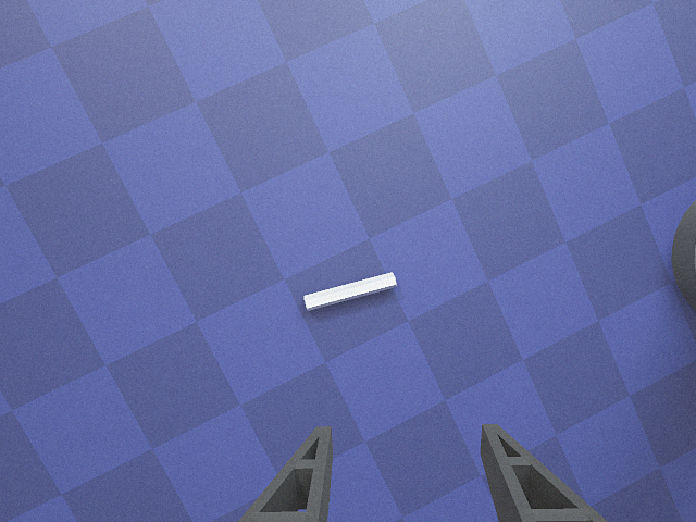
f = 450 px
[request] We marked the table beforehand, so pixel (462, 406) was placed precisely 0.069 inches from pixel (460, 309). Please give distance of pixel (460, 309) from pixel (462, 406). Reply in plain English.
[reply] About 2.4 inches, going by the photo. Is 0.069 inches a typo?
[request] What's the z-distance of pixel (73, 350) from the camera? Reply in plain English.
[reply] Maybe 9.9 inches.
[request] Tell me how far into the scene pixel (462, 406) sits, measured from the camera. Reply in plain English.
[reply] It's roughly 10.7 inches from the lens.
